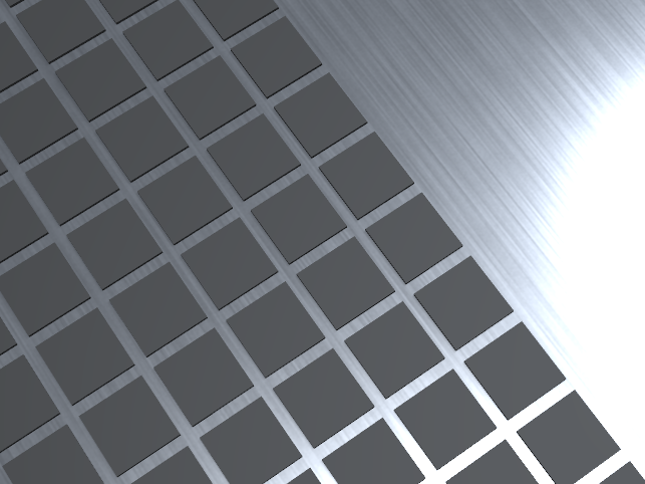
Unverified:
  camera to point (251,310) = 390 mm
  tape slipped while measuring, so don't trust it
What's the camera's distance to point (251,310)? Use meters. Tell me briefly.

0.307 m or so.

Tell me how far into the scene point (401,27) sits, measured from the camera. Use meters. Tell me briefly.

That's 0.332 m.

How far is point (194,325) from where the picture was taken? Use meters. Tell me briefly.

I'd estimate 0.306 m.

